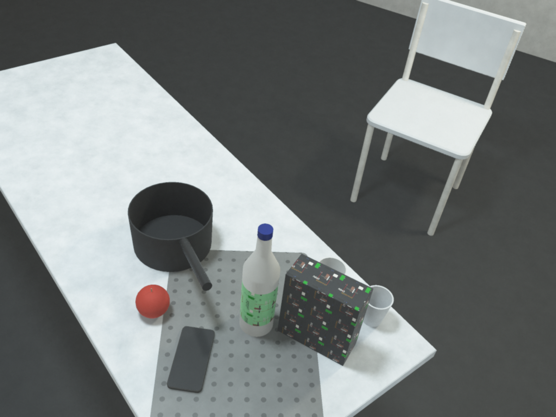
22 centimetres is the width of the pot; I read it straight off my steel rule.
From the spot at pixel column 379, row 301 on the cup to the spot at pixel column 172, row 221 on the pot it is 66.6 centimetres.
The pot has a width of 22 centimetres.
